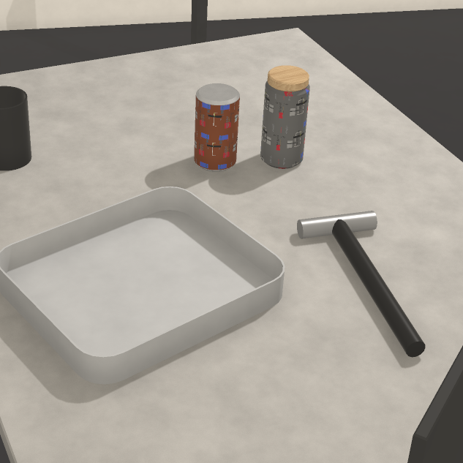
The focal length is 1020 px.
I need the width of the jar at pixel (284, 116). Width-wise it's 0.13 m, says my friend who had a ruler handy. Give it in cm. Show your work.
True span: about 13.0 cm (as stated)
So the width is 13.0 cm.
